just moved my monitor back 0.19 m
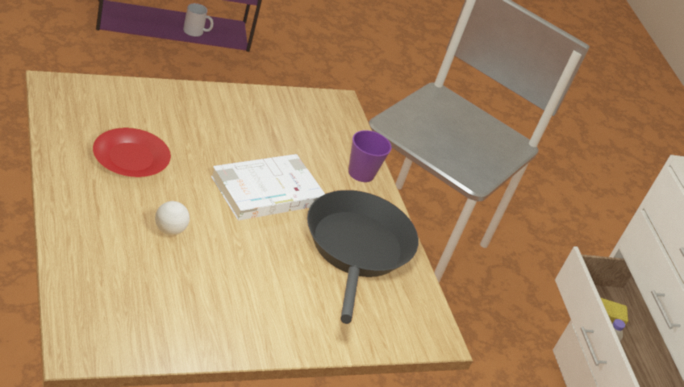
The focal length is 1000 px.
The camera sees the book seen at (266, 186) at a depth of 2.11 m.
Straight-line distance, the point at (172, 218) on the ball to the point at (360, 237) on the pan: 0.41 m.
